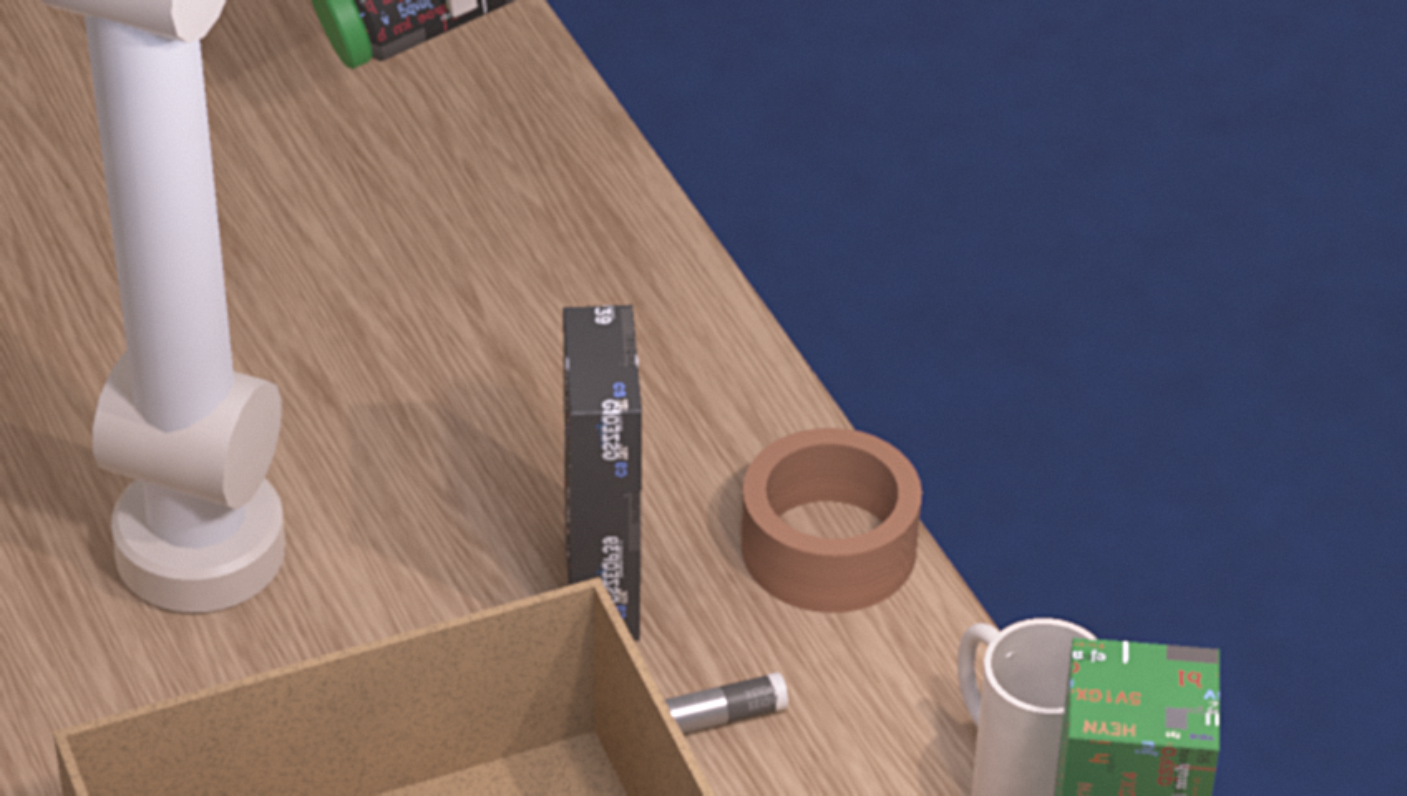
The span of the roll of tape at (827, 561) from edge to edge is 10 cm.
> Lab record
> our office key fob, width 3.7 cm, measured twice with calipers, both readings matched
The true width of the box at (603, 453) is 4 cm.
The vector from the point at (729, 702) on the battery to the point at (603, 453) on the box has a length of 16 cm.
